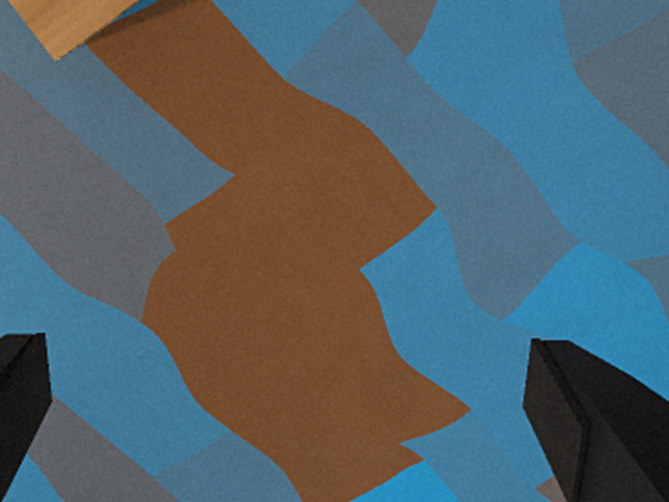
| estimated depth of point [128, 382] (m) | 0.31 |
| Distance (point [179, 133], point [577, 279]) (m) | 0.15 |
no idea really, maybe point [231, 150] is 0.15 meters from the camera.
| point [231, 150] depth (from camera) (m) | 0.28 |
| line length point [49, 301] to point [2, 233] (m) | 0.03 |
